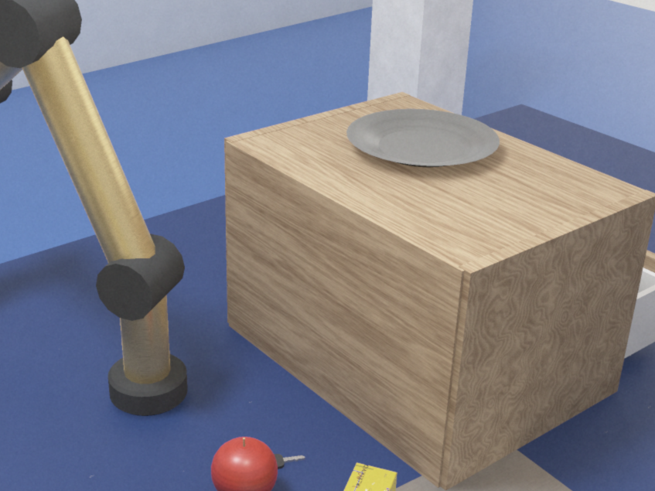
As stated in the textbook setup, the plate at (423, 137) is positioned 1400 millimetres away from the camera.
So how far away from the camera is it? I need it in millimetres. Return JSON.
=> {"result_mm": 1400}
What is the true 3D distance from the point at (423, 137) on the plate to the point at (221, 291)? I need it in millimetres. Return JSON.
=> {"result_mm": 435}
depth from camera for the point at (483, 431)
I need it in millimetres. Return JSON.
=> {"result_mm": 1214}
